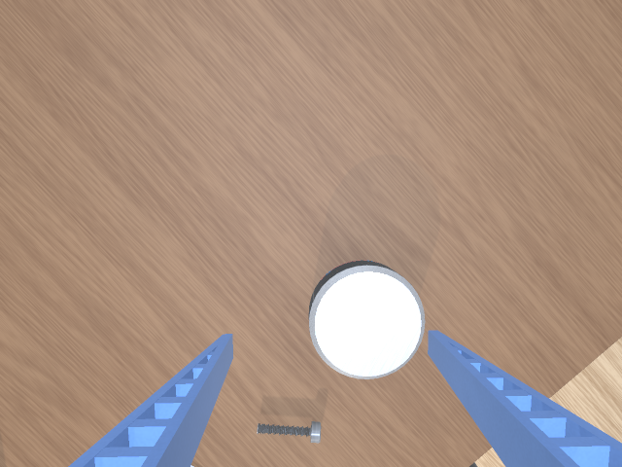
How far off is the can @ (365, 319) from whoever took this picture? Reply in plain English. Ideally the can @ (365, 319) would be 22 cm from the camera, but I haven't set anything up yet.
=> The depth is 26.2 cm.
